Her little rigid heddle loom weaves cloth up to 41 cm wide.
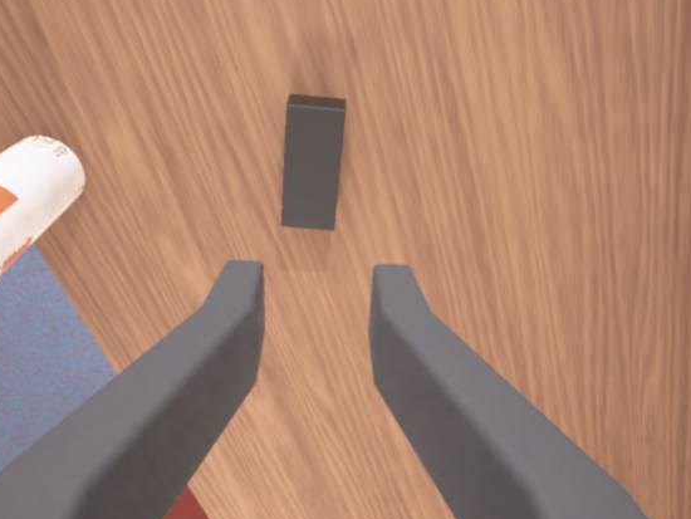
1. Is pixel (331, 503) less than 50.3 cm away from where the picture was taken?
no
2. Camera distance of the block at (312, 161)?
~38.6 cm
